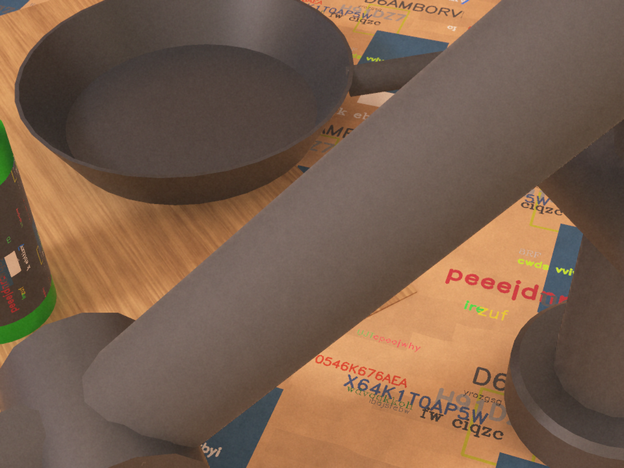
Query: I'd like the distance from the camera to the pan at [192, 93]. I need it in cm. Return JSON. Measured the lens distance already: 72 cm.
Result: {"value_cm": 72}
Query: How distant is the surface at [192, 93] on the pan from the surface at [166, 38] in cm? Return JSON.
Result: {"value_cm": 7.2}
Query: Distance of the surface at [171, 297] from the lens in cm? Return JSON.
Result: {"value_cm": 39.5}
